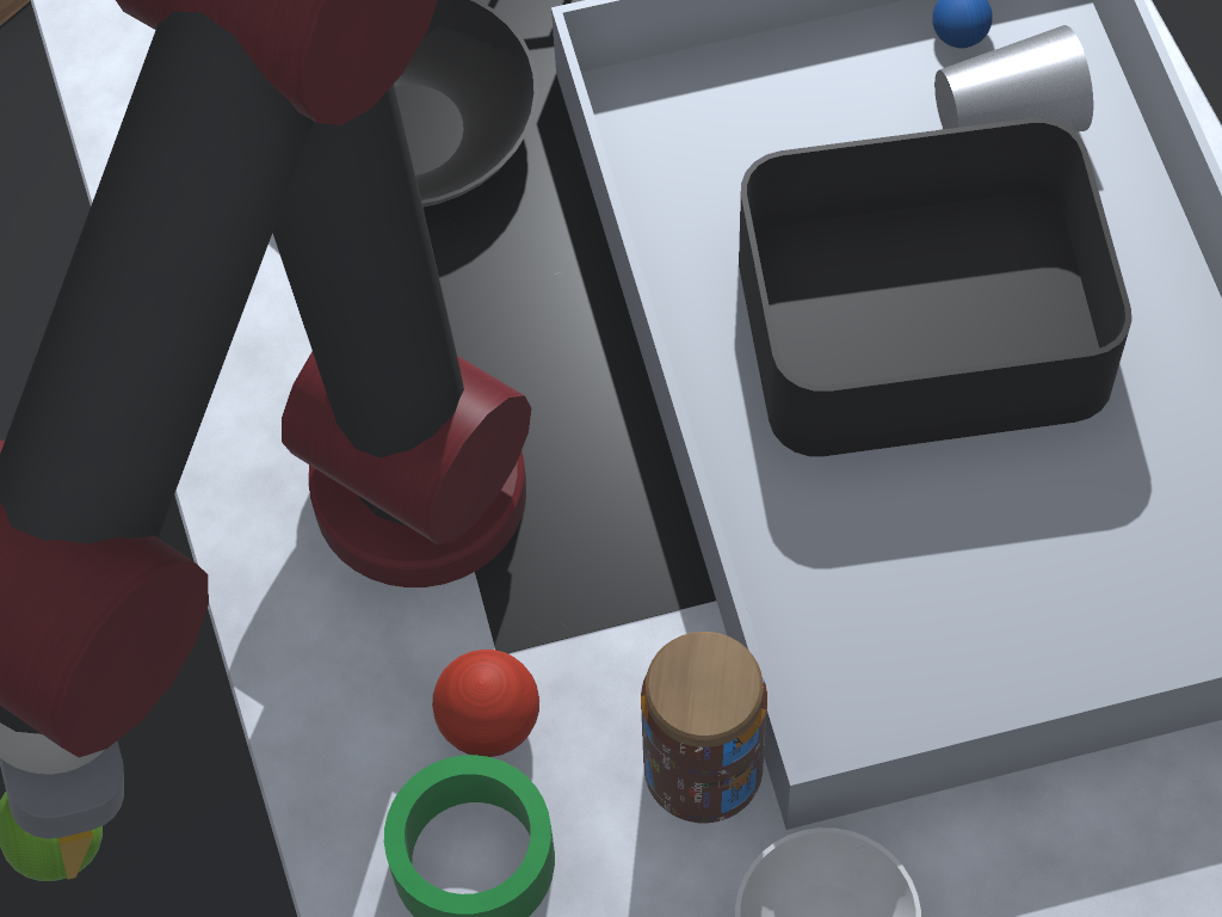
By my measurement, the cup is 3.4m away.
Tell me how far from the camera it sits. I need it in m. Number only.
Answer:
3.4
